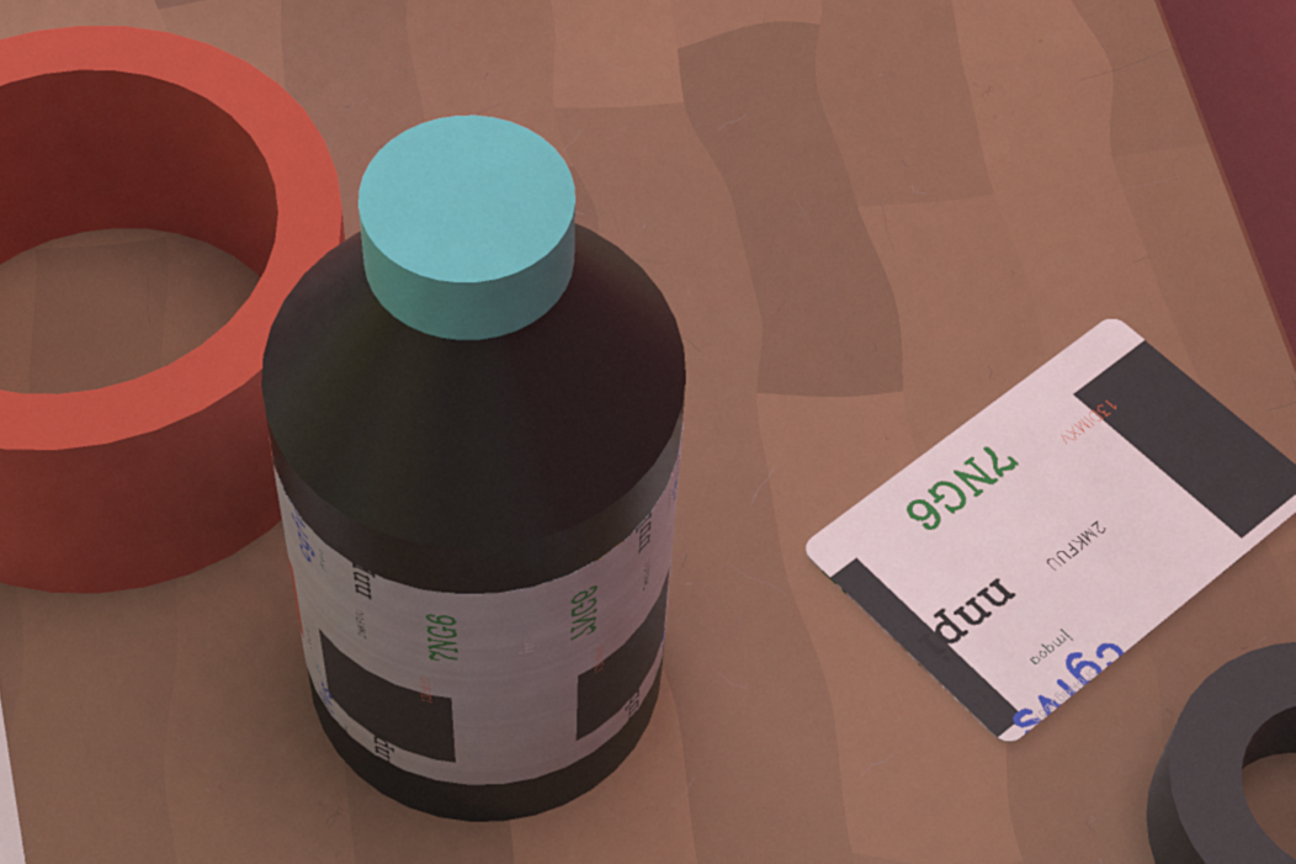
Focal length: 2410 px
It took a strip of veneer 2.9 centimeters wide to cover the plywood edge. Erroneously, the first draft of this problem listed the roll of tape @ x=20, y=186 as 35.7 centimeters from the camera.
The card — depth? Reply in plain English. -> Looks like 45.4 centimeters.
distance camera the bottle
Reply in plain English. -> Roughly 34.3 centimeters from the viewpoint.
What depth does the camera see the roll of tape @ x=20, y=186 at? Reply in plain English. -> The depth is 48.1 centimeters.
